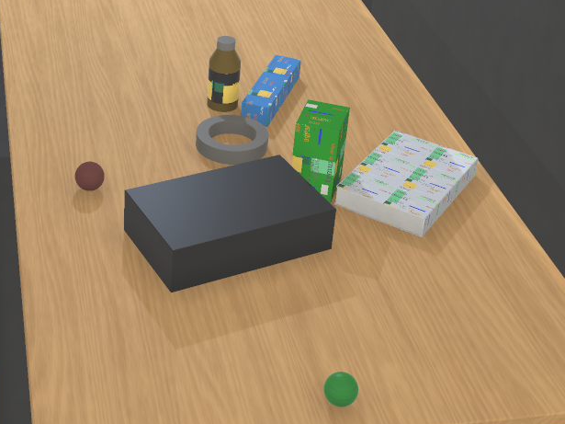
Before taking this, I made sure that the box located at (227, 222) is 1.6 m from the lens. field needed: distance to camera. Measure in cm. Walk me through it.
Distance from the camera = 160.0 cm (from the question)
Answer: 160.0 cm
